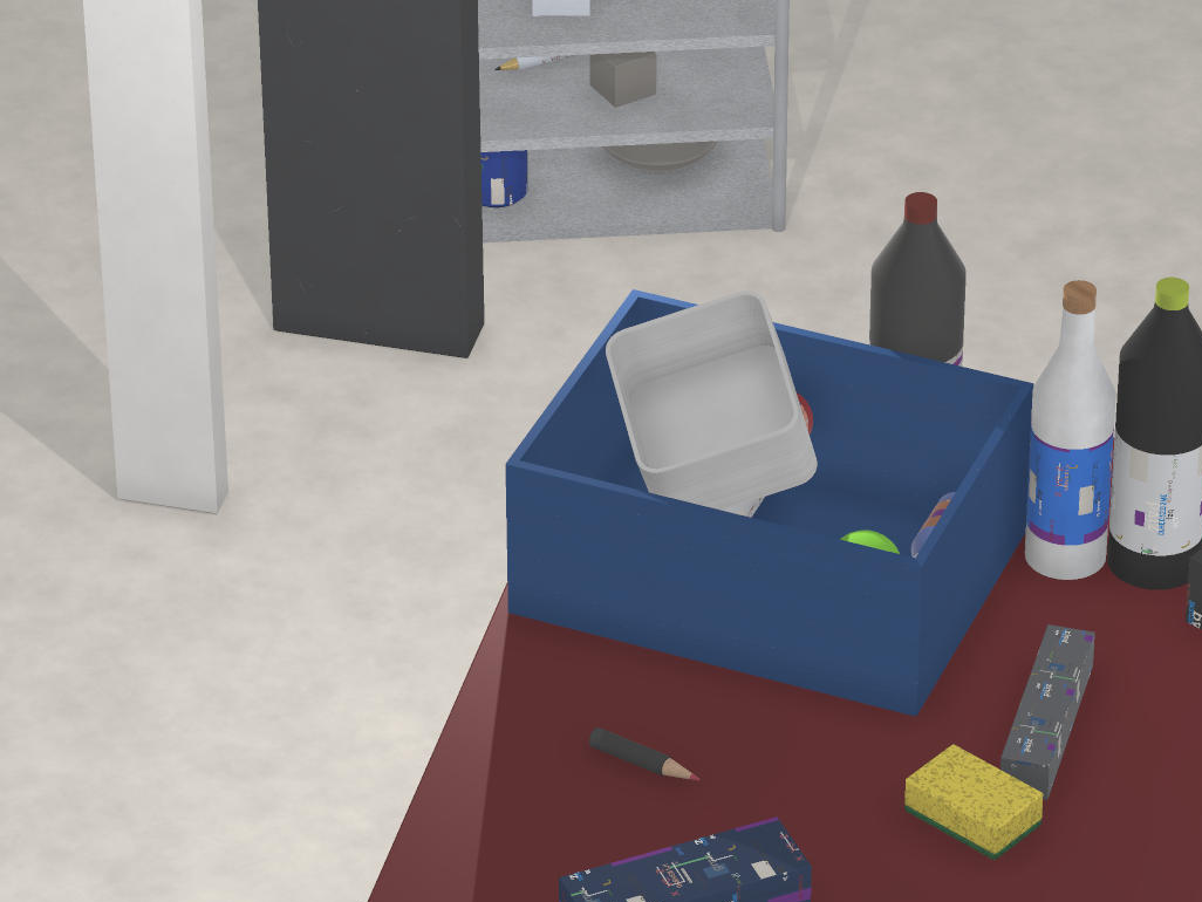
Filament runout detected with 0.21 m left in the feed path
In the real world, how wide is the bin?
In reality, the bin is 0.16 m wide.
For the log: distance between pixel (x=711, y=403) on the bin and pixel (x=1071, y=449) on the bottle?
Between pixel (x=711, y=403) on the bin and pixel (x=1071, y=449) on the bottle, the distance is 0.34 m.
